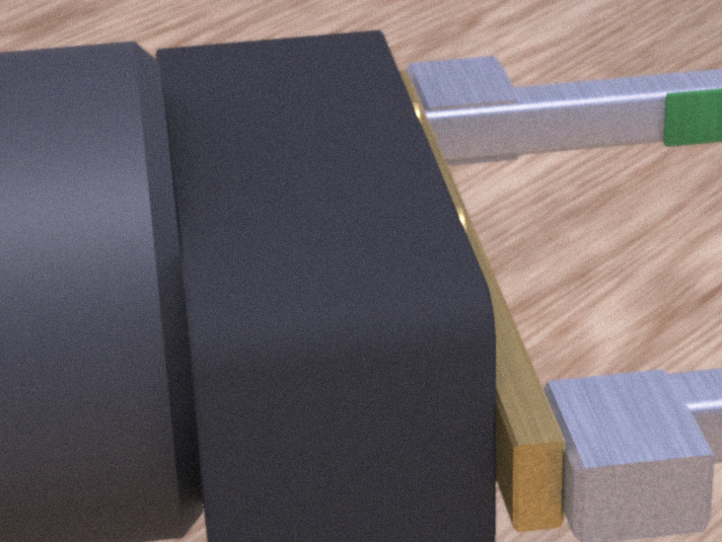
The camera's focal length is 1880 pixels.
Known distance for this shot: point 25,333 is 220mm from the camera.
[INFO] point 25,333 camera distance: 220mm
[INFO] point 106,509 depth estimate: 234mm
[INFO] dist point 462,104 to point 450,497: 89mm
